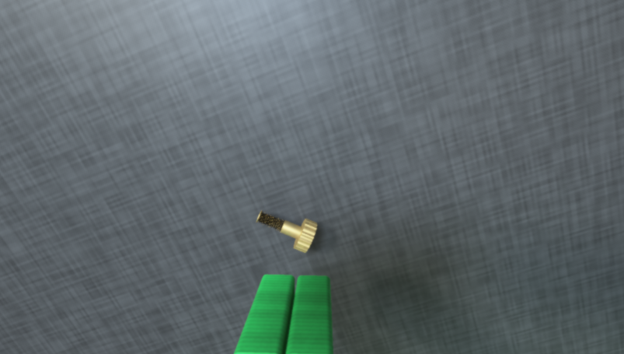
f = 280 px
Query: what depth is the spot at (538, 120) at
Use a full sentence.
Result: Seen from the camera, the spot at (538, 120) lies at a depth of 4.7 inches.
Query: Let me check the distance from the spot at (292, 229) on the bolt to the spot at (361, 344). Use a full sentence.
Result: The straight-line distance between the spot at (292, 229) on the bolt and the spot at (361, 344) is 3.1 inches.
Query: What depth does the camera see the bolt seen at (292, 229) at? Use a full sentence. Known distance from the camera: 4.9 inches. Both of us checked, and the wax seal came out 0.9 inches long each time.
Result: The bolt seen at (292, 229) sits 4.9 inches from the camera.
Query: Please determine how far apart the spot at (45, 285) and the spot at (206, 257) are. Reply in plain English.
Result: Straight-line distance, the spot at (45, 285) to the spot at (206, 257): 3.3 inches.
